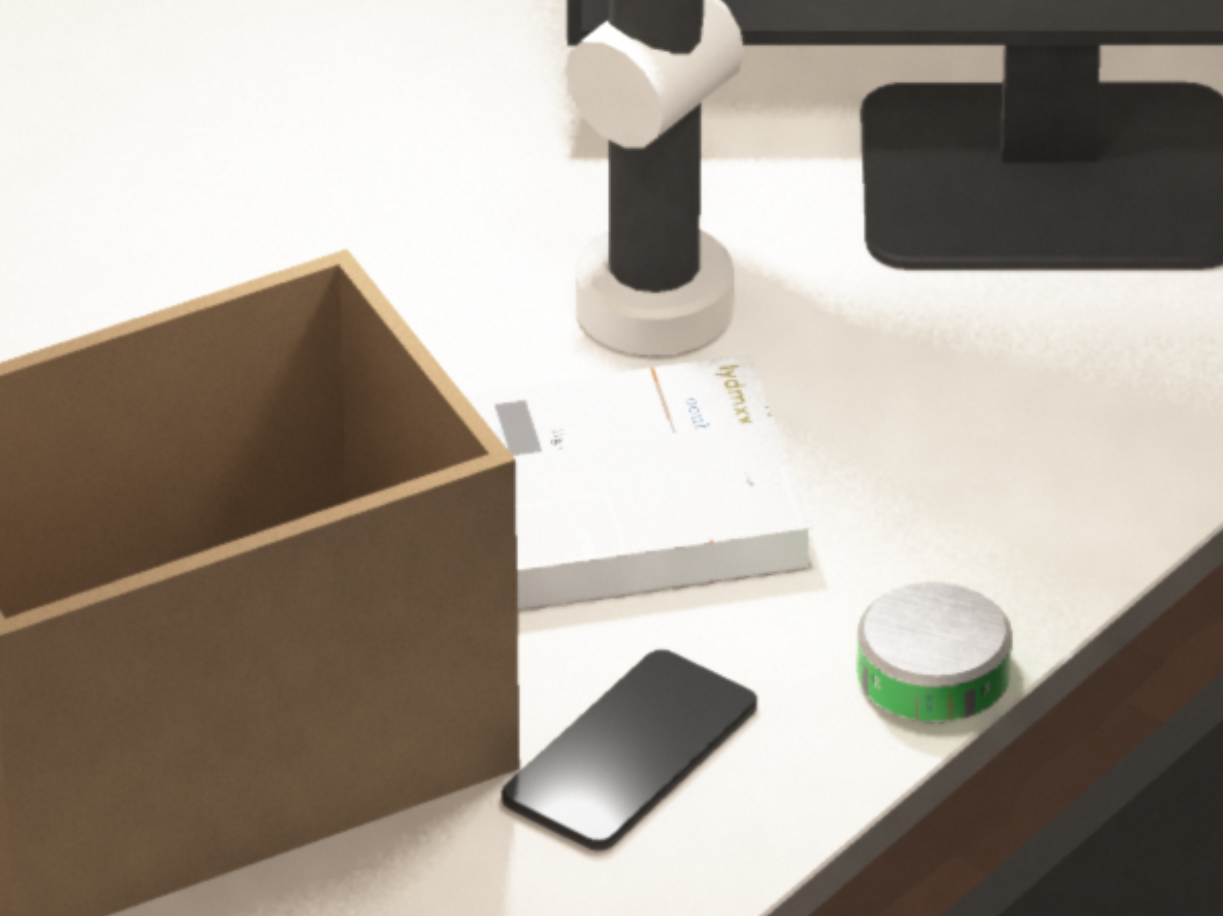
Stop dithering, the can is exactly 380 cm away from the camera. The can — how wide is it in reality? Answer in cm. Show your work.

Depth ≈ 380.0 cm (as stated)
Edge pixels: (856, 652), (1011, 652)
Size in pixels = 1011 - 856 = 155 px
Focal length ≈ 8210 px
Actual size = depth · size in pixels / focal length = 380.0 · 155 / 8210 = 7.2 cm
